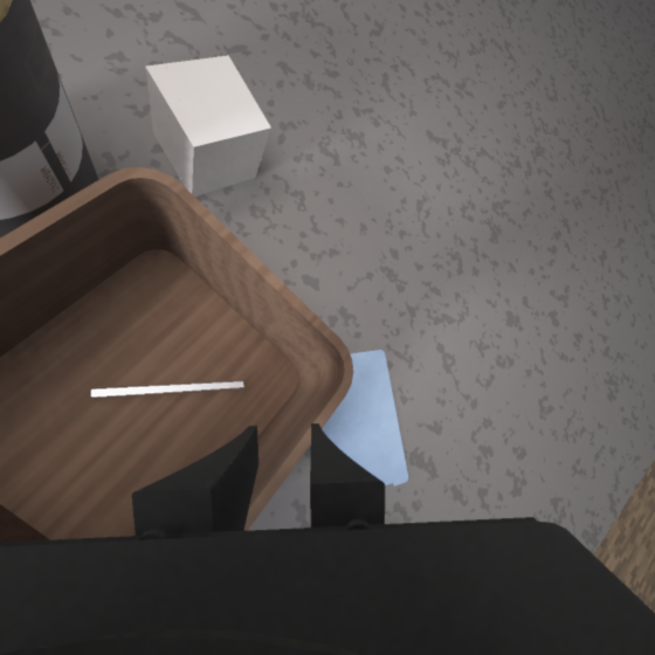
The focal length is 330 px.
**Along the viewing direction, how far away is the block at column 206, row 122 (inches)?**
6.5 inches

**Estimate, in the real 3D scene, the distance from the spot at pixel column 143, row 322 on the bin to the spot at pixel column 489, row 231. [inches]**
11.1 inches

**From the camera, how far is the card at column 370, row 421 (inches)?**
8.4 inches

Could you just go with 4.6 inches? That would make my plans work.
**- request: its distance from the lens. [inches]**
8.4 inches

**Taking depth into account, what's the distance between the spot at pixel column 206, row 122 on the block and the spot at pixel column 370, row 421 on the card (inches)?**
7.5 inches

